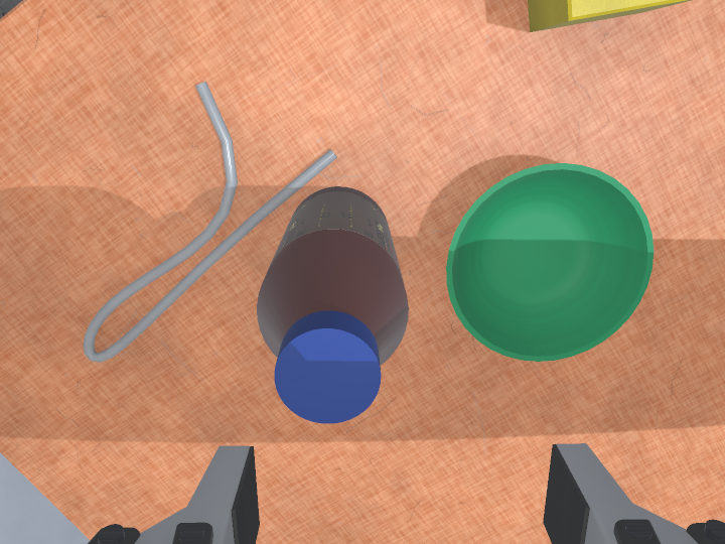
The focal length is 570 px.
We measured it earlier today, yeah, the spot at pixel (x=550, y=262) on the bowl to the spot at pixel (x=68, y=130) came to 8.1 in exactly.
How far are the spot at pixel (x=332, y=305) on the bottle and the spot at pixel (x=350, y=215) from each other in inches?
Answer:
Straight line: 2.3 in.
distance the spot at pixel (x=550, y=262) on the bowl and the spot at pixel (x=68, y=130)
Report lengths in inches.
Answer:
I get 8.1 in.
